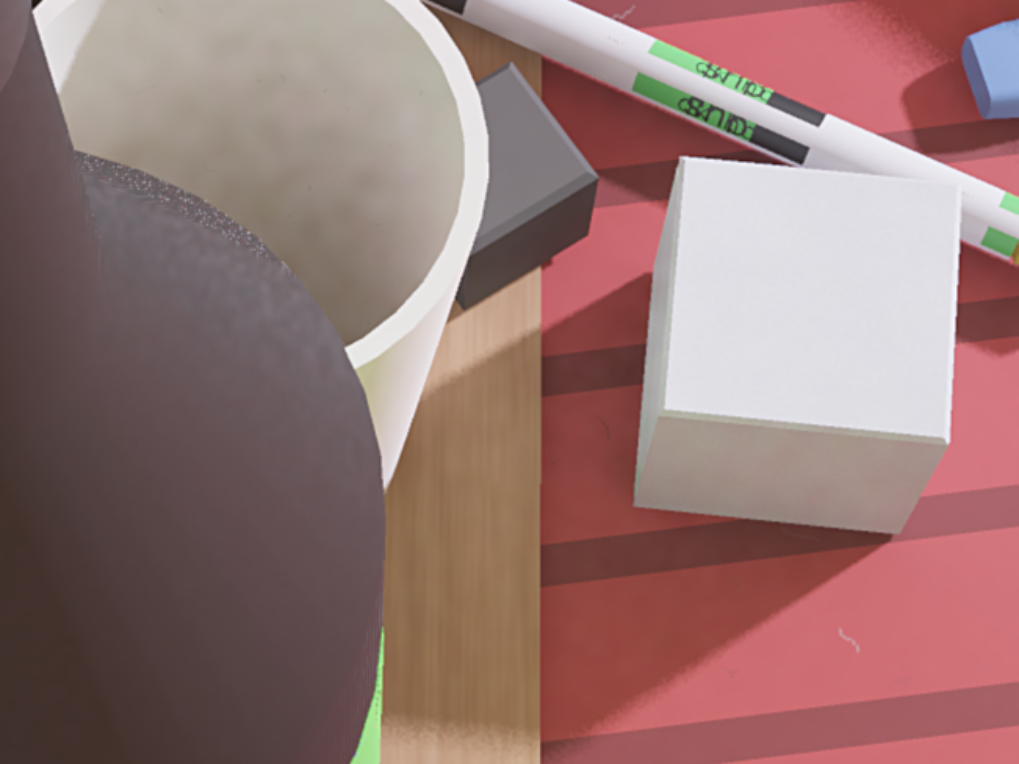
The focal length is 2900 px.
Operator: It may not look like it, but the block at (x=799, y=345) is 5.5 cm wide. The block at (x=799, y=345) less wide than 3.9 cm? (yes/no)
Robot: No.
